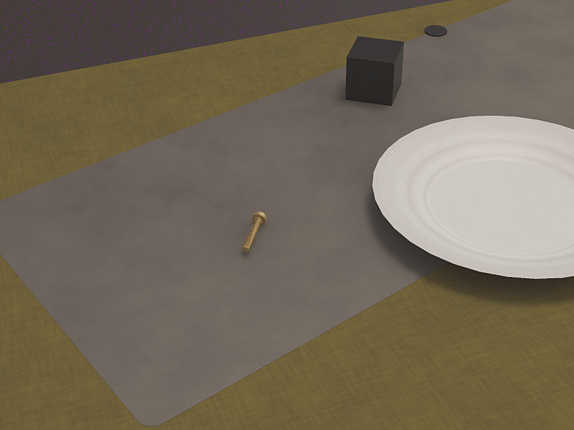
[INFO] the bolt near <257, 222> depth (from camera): 62 cm.
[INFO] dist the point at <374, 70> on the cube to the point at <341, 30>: 14.1 cm.
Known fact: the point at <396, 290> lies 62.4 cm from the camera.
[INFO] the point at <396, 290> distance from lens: 62.4 cm.
